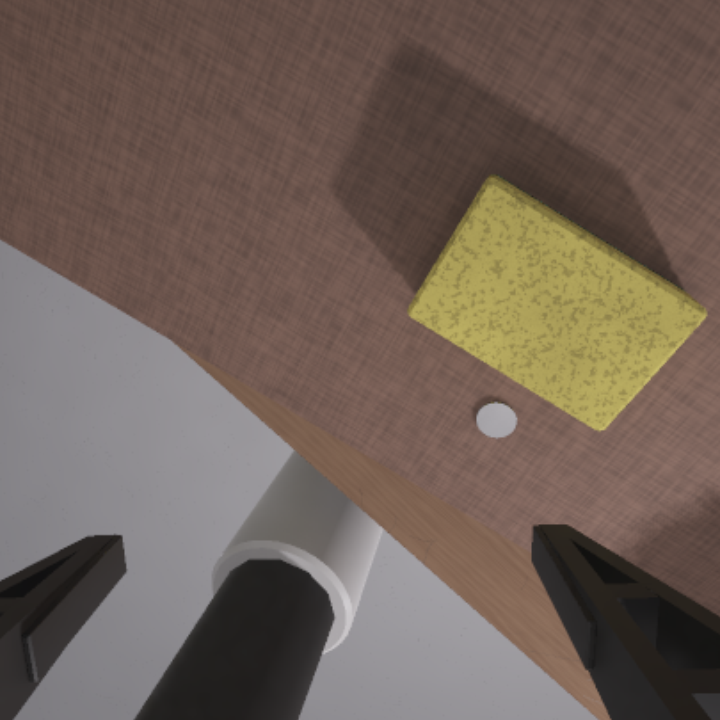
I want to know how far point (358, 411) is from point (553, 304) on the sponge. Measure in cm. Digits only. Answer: 11.8
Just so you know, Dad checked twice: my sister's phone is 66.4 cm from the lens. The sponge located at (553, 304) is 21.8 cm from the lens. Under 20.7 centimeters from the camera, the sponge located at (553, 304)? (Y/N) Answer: N.
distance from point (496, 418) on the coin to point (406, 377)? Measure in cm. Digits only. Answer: 4.9
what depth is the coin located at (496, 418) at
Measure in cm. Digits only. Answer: 27.2
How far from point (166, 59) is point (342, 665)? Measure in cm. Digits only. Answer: 150.7
